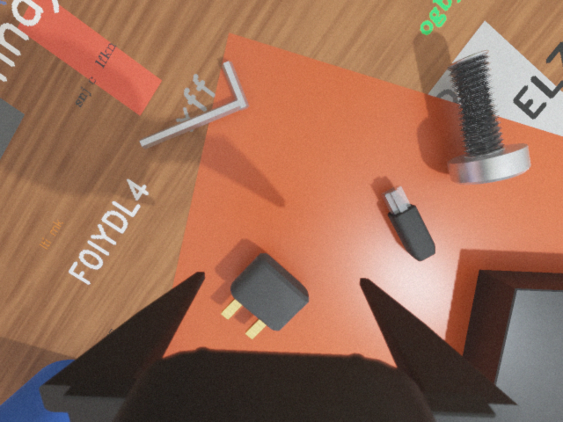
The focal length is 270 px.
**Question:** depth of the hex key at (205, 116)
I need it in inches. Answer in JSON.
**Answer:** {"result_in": 6.4}

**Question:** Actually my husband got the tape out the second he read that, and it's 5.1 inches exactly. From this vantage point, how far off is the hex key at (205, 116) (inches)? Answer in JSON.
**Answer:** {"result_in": 5.1}

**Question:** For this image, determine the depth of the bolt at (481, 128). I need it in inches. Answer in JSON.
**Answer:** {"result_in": 4.6}

